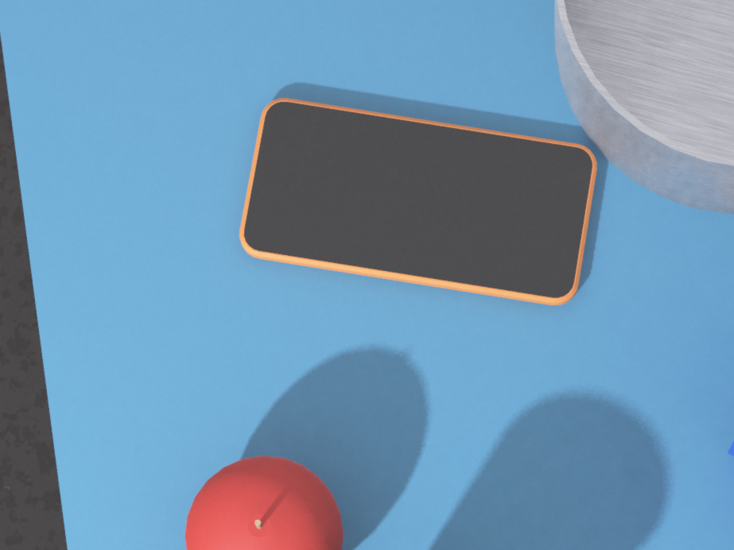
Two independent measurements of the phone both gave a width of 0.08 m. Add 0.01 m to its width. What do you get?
0.09 m
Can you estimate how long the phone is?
~0.16 m
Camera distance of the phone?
~1.47 m
